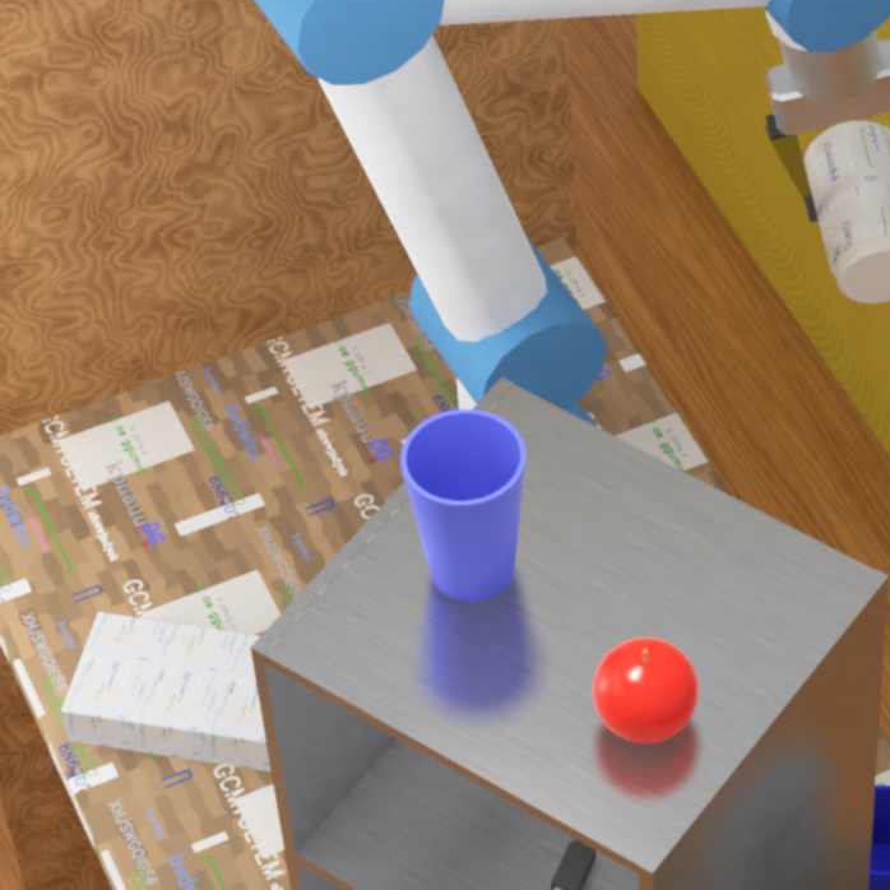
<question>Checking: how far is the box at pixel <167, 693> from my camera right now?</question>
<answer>2.56 m</answer>
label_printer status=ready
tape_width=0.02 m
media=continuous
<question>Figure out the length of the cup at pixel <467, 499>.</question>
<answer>0.12 m</answer>
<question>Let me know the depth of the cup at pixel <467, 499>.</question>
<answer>2.12 m</answer>
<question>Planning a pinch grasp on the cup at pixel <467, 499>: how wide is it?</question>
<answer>0.07 m</answer>
